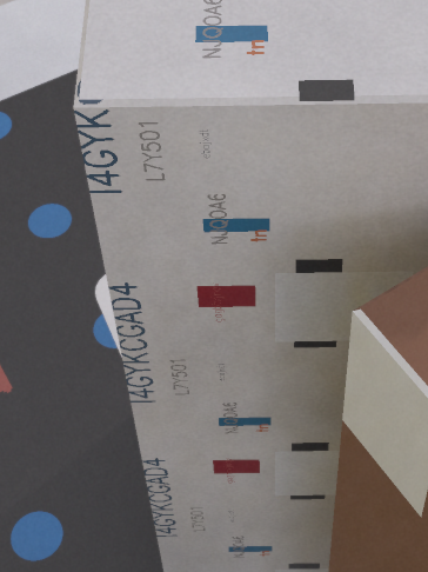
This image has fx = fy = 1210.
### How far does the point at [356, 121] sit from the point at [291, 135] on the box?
1 centimetre

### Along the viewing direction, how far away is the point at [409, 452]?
17.6 centimetres

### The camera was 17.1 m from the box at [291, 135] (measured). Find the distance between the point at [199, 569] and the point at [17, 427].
8.5 centimetres

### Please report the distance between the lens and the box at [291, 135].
I think there's been a mix-up: it looks like 17.1 centimetres, not 17.1 m.

